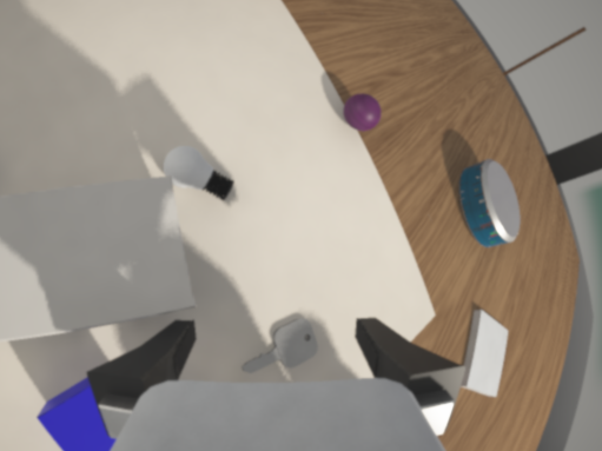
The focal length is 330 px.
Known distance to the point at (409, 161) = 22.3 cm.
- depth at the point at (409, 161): 22.3 cm.
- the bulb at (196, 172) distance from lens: 12.2 cm.
